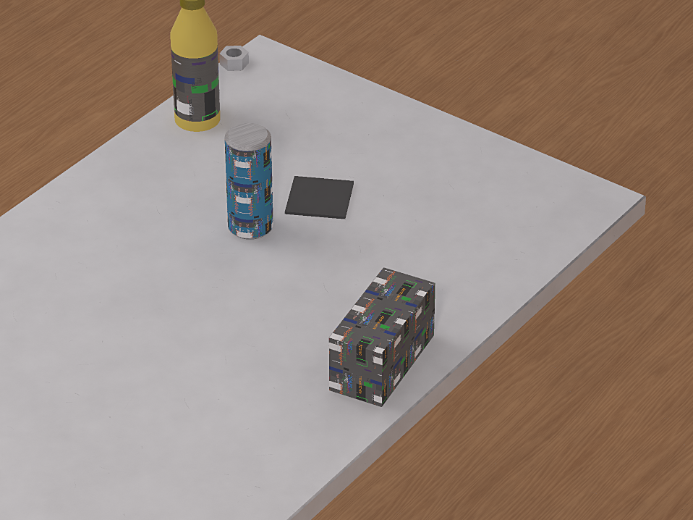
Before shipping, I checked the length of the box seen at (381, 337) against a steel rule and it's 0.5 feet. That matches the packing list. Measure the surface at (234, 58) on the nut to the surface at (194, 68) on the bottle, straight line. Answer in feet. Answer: Approx. 0.5 feet.
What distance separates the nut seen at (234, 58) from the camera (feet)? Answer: Approx. 10.6 feet.
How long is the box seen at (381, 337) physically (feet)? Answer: 0.5 feet.
